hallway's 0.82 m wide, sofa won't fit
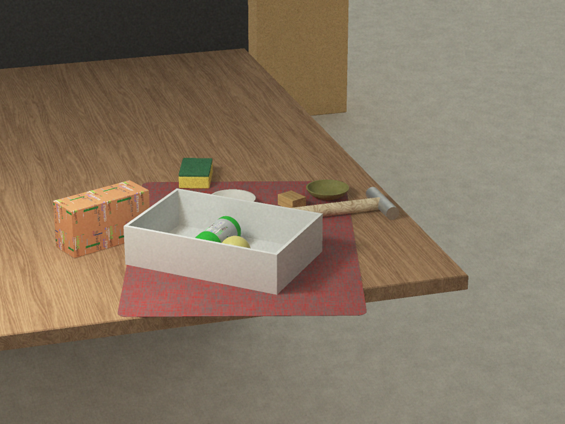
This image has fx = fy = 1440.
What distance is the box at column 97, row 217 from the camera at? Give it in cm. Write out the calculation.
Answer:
Actual span ≈ 11.0 cm
Opposite edges: (94, 189), (110, 247)
Span in the image = sqrt((110 - 94)^2 + (247 - 189)^2) = 60 px
Distance from the camera = focal length * actual span / span in the image = 1440 * 11.0 / 60 = 264.0 cm
